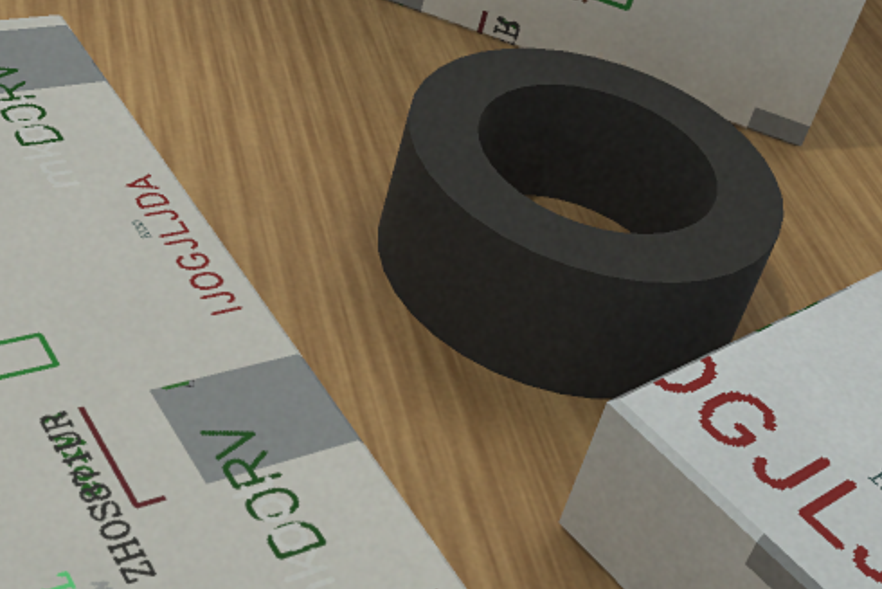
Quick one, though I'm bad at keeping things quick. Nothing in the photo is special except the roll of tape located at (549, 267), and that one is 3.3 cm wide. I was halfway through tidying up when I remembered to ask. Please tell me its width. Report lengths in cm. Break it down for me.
Actual size ≈ 3.3 cm (from the question)
No estimate is needed, so the answer is 3.3 cm.
